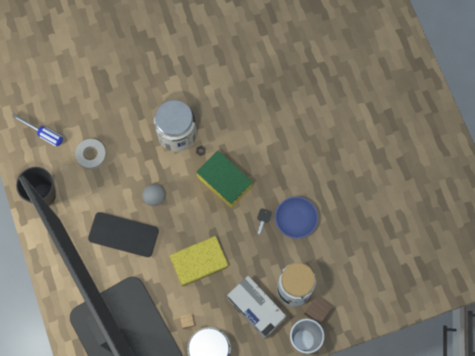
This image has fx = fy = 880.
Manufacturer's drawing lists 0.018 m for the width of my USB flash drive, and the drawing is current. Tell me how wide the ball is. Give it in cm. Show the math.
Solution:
Depth ≈ 187.3 cm
Endpoints: (146, 203), (161, 187)
Apparent span = √((161 - 146)² + (203 - 187)²) = 22 px
Real span = depth × apparent span / focal length = 187.3 × 22 / 880 = 4.7 cm
